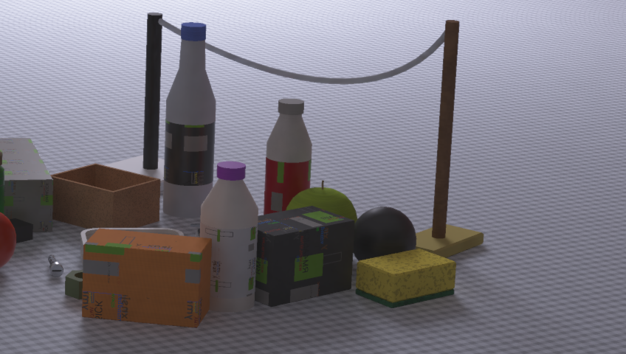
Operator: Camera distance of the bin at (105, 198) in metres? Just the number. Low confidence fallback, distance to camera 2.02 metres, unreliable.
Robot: 2.5
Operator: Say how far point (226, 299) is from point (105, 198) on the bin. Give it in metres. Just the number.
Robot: 0.31
